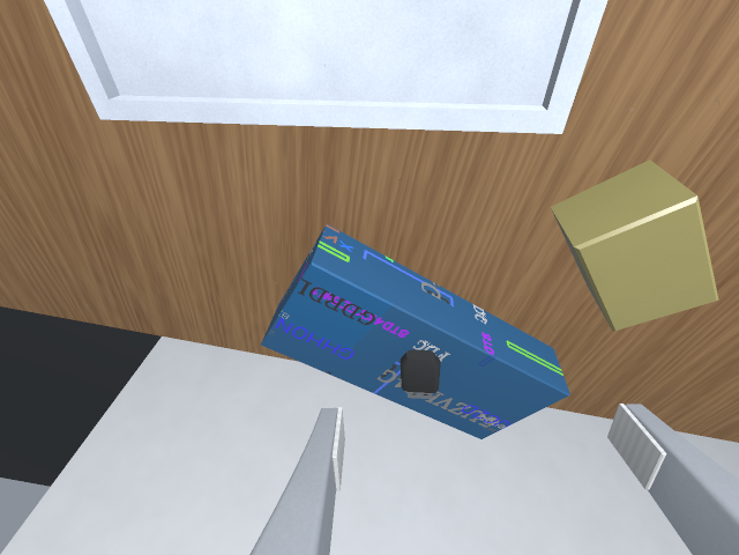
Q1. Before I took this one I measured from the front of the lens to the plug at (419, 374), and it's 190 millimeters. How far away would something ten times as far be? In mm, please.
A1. 1900 millimeters

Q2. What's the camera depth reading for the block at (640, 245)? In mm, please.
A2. 136 millimeters

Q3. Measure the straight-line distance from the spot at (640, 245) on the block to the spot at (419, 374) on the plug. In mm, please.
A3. 115 millimeters

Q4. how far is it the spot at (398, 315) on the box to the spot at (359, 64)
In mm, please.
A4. 111 millimeters

